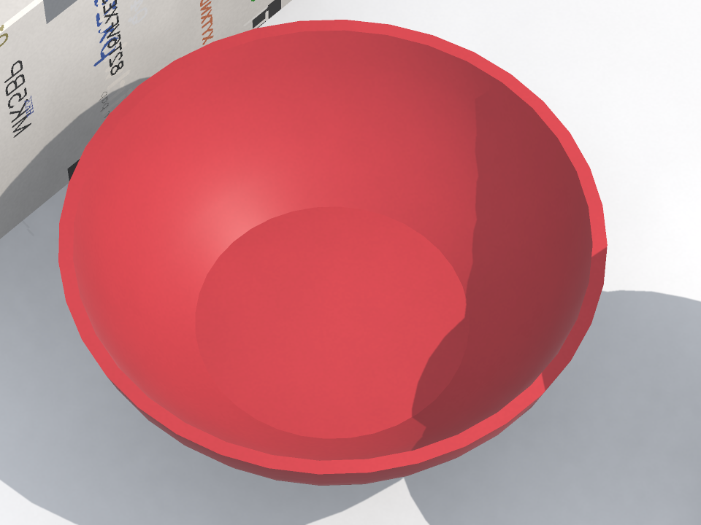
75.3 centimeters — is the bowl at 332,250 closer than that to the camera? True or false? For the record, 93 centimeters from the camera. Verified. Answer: false
